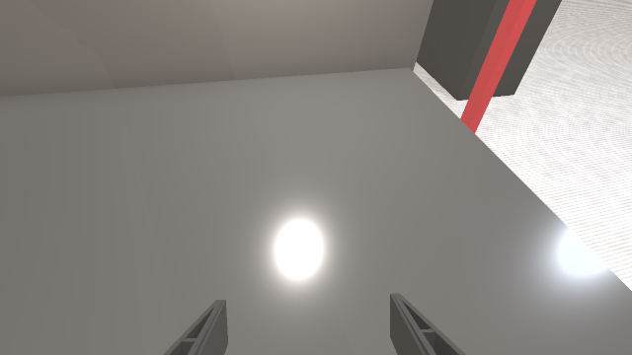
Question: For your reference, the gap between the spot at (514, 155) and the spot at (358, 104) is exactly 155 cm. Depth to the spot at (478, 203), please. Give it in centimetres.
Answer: 56 cm

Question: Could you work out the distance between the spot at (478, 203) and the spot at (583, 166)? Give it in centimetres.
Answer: 179 cm

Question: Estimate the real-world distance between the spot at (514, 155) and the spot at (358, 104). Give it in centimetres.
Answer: 155 cm

